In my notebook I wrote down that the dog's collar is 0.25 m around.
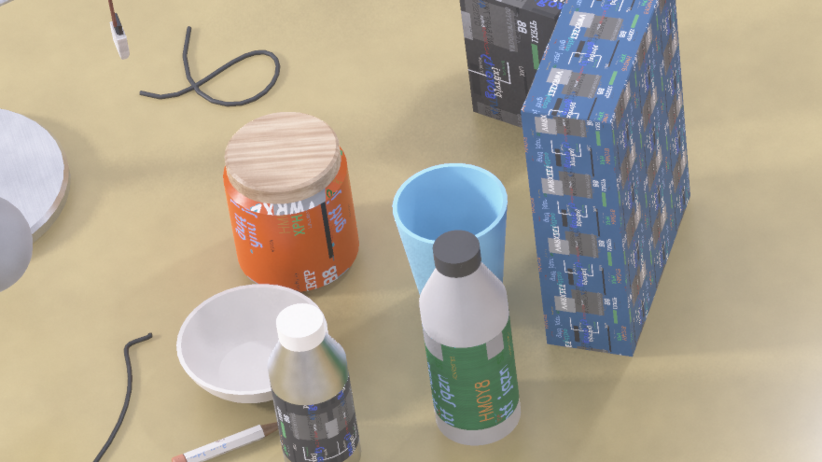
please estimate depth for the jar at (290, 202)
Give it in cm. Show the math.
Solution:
Actual size ≈ 8.3 cm
Edge pixels: (229, 212), (351, 191)
Apparent size = √((351 − 229)² + (212 − 191)²) = 124 px
Focal length ≈ 4310 px
Depth = focal length × actual size ÷ apparent size = 4310 × 8.3 ÷ 124 = 288.5 cm
